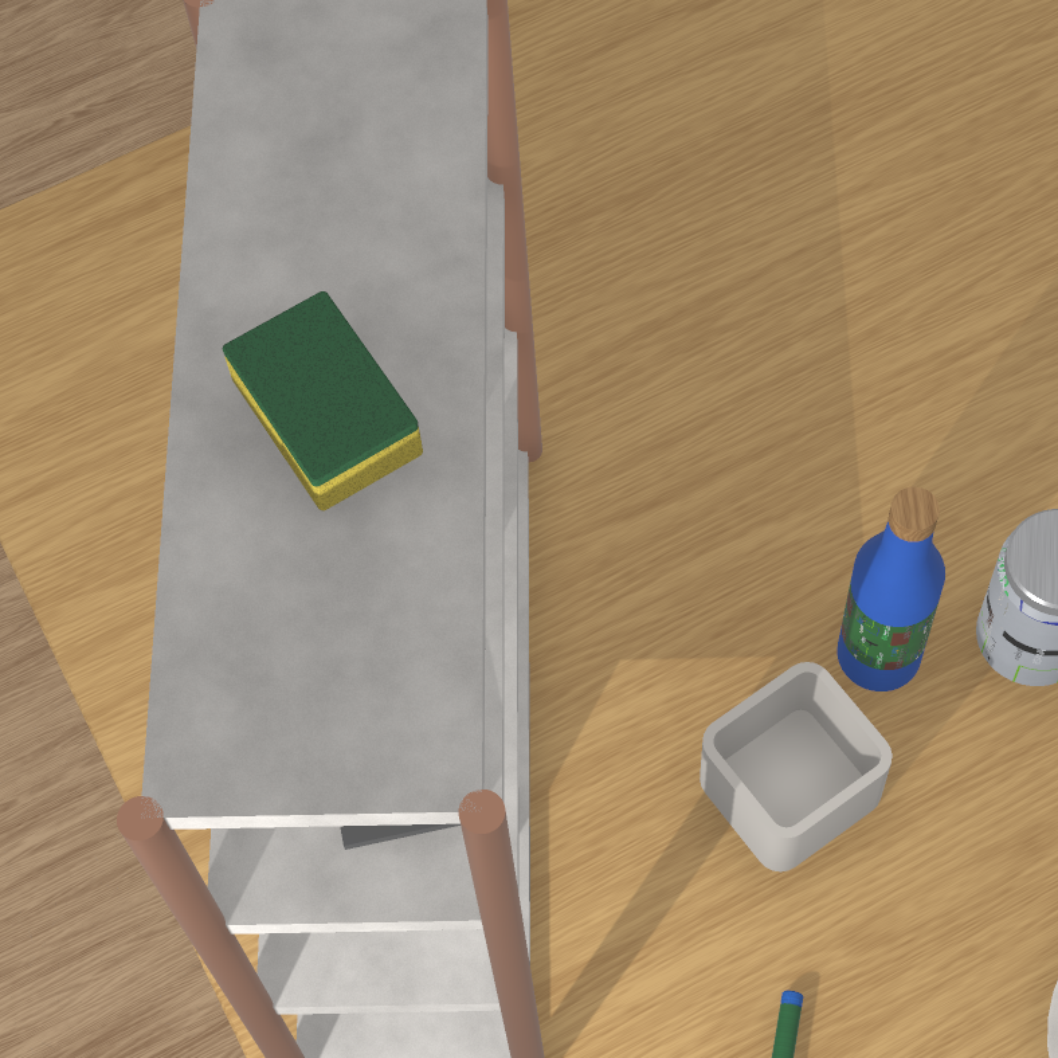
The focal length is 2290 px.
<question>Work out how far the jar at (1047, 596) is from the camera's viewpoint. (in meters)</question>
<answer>1.49</answer>
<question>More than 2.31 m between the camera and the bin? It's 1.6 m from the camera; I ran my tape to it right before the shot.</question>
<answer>no</answer>
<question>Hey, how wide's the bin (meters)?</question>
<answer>0.12</answer>
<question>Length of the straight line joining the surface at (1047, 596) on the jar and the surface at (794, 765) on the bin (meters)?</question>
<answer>0.22</answer>
